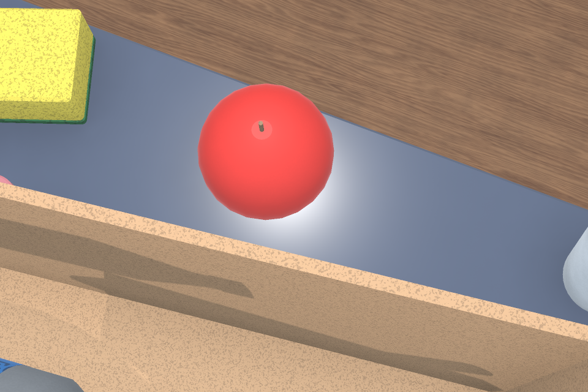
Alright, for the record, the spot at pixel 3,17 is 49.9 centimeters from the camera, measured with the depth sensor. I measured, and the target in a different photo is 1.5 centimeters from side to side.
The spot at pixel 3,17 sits 49.9 centimeters from the camera.
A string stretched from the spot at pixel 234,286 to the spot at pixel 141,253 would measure 4.1 centimeters.
